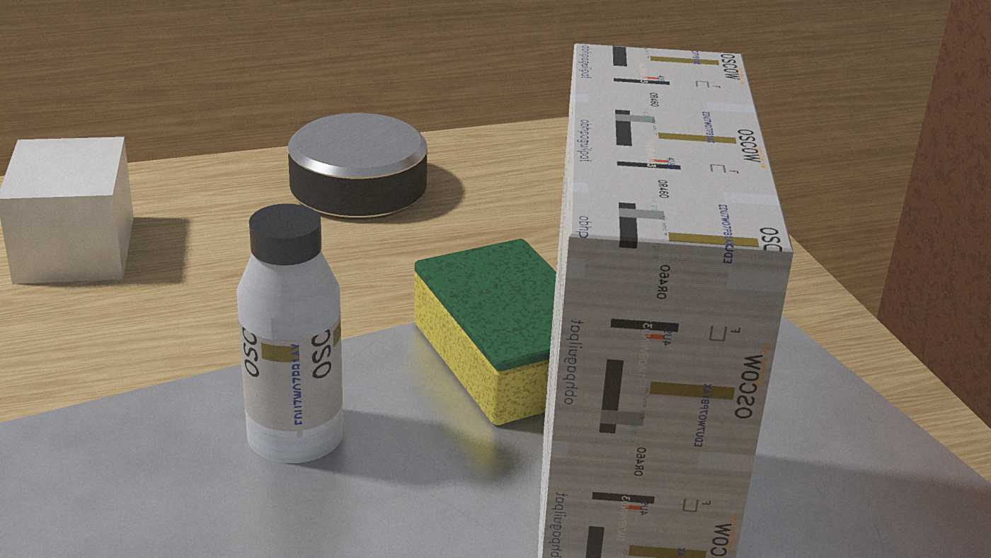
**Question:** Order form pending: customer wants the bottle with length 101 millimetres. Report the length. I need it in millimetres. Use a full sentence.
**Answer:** The true length of the bottle, not its pixel size, is 119 millimetres.

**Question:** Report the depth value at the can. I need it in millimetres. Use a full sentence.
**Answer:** The camera is separated from the can by 766 millimetres.

